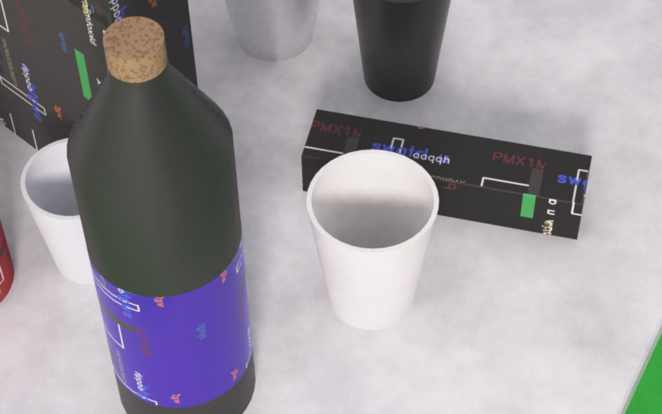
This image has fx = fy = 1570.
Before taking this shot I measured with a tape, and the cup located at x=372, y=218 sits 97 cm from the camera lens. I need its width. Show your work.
Distance from the camera = 97.0 cm (your figure)
Edge pixels: (310, 222), (425, 253)
Apparent span = √((425 - 310)² + (253 - 222)²) = 119 px
Actual span = distance from the camera · apparent span / focal length = 97.0 · 119 / 1570 = 7.4 cm
